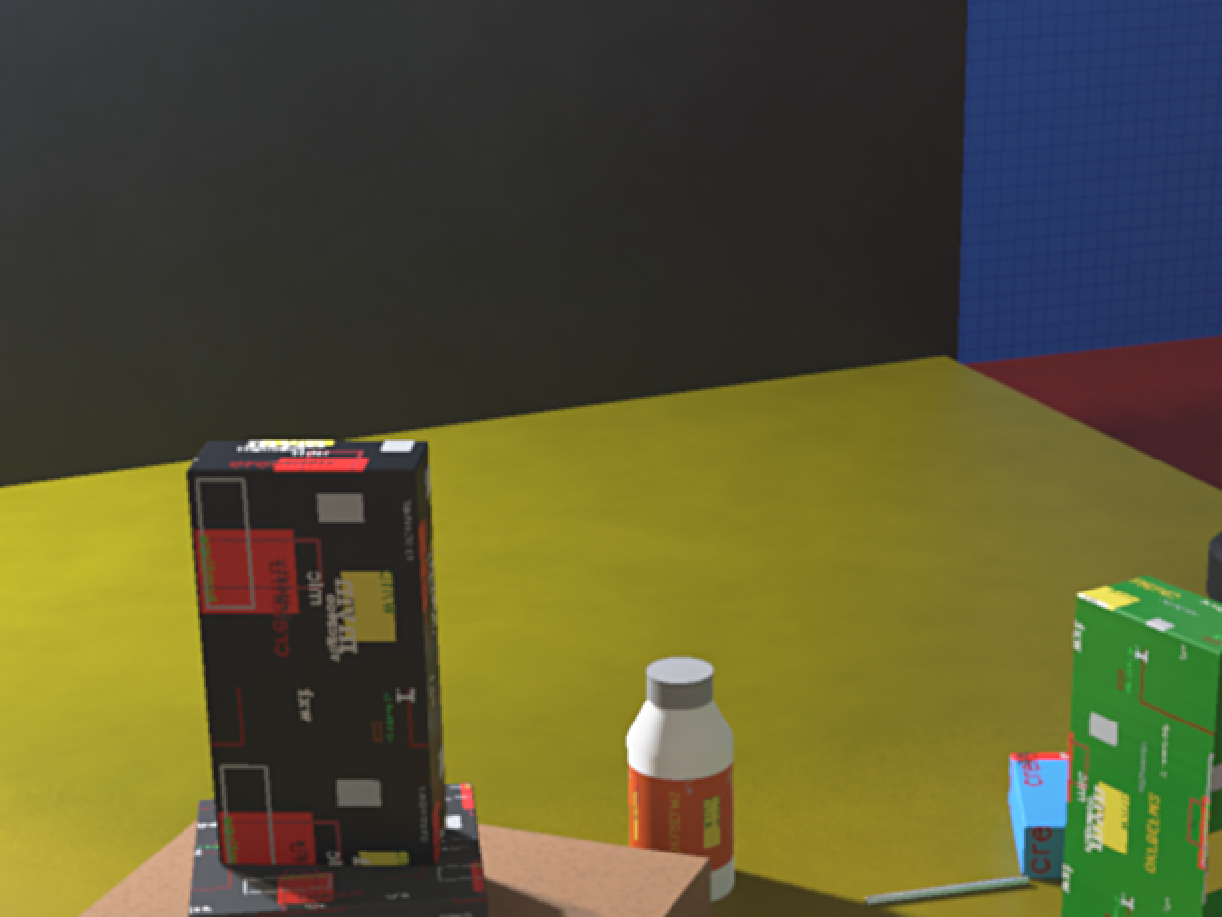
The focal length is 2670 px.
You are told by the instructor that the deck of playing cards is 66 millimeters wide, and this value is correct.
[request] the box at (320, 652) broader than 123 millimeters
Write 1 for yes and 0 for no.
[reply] 0
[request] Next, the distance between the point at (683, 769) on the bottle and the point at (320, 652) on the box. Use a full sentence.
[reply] In the real scene, the point at (683, 769) on the bottle and the point at (320, 652) on the box are separated by 217 millimeters, point to point.
